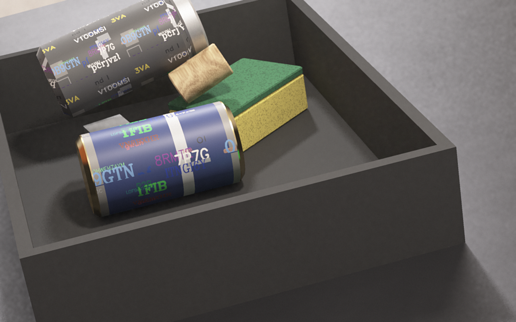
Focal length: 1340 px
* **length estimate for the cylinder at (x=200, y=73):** 4.7 cm
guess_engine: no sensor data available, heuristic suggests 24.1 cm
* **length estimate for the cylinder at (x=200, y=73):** 4.7 cm
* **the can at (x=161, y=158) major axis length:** 12.4 cm
